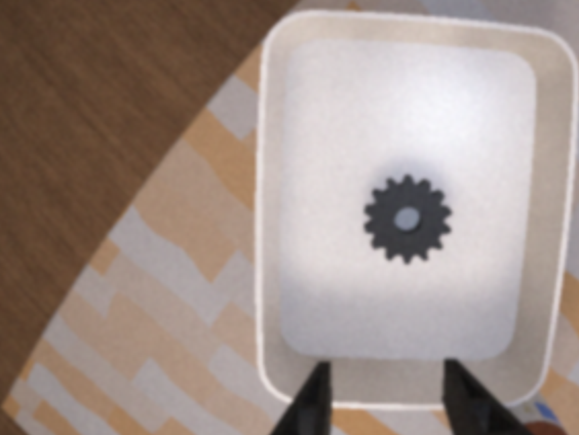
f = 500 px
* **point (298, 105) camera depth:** 25 cm.
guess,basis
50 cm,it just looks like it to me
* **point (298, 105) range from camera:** 25 cm.
